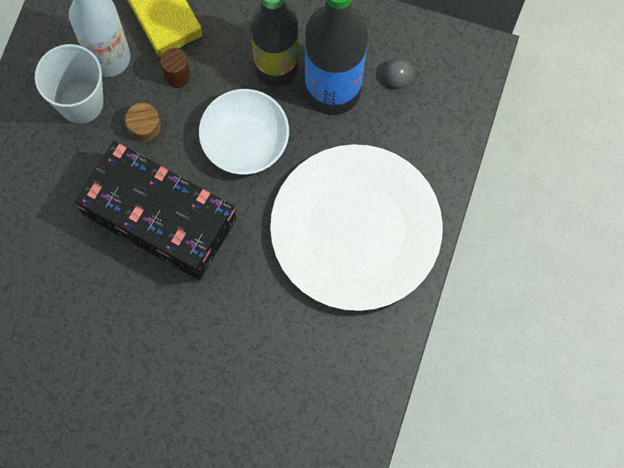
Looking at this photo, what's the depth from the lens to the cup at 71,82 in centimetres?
171 centimeters
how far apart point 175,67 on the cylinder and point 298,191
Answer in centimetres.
23 centimeters
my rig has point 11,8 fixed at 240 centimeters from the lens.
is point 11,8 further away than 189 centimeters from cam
yep
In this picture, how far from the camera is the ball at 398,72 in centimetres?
164 centimeters
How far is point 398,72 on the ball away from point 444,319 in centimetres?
72 centimeters
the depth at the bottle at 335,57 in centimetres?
148 centimeters
